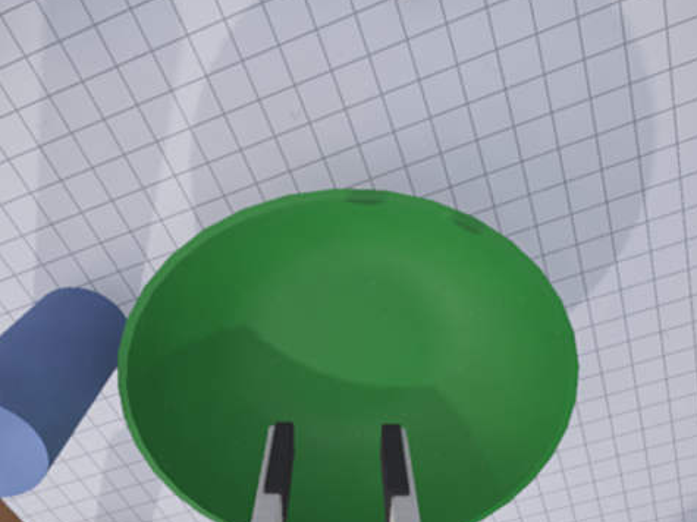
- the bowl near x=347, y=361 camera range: 203 millimeters
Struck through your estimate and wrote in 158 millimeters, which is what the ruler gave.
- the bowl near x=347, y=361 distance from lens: 158 millimeters
